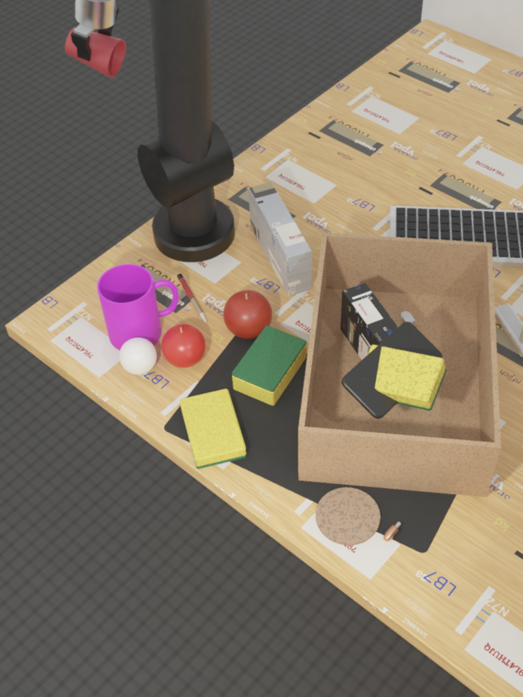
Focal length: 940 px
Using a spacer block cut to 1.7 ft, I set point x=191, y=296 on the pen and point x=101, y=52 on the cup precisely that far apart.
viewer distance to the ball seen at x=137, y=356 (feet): 5.3
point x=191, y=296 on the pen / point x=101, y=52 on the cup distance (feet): 1.7
